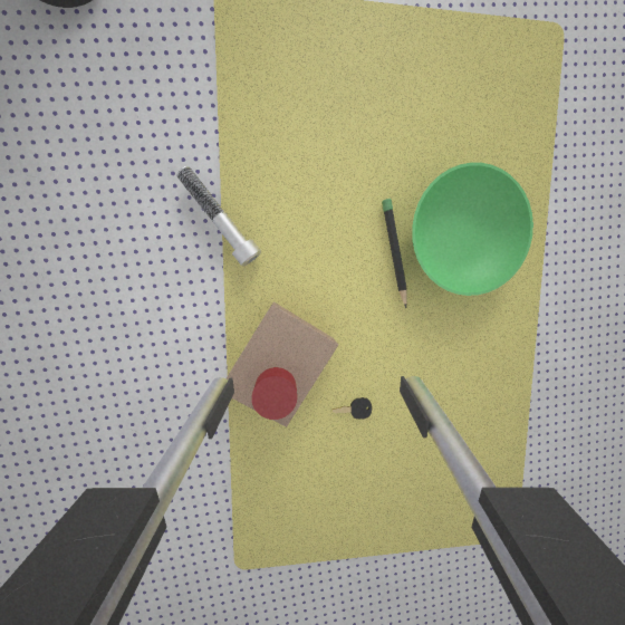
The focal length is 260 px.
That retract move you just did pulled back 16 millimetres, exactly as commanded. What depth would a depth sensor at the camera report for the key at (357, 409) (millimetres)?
Around 296 millimetres
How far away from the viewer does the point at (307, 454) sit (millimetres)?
Around 299 millimetres
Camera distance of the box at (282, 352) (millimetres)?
Around 248 millimetres
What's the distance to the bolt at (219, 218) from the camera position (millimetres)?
Around 243 millimetres
